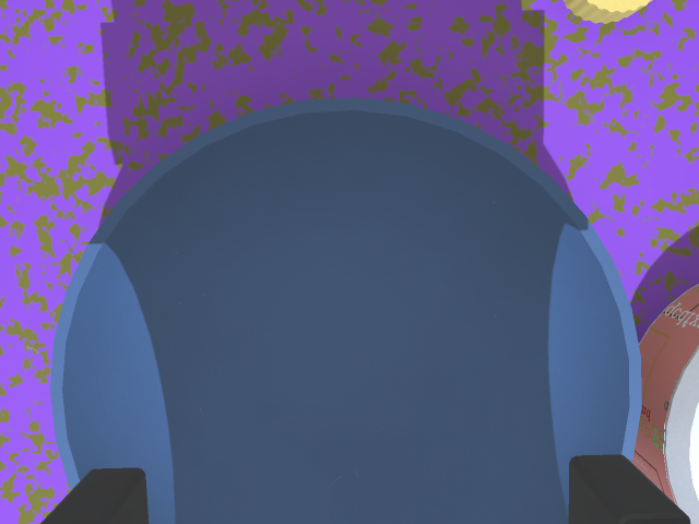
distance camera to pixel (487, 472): 18.6 centimetres
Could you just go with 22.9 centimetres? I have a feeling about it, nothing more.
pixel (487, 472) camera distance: 18.6 centimetres
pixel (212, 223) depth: 17.4 centimetres
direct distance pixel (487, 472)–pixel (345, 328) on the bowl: 5.9 centimetres
